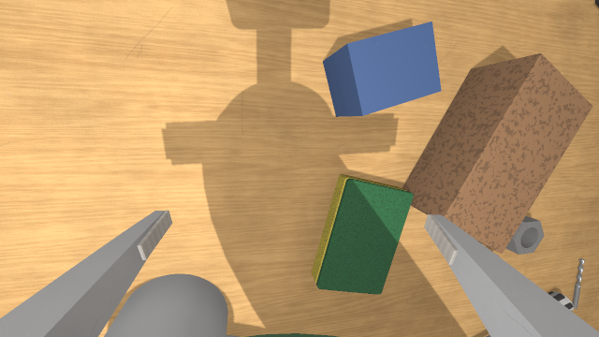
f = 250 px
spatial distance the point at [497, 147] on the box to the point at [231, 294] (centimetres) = 25.7
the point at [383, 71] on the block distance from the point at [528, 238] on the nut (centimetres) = 28.1
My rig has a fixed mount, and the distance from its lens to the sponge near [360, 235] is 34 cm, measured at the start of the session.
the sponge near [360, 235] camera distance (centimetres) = 34
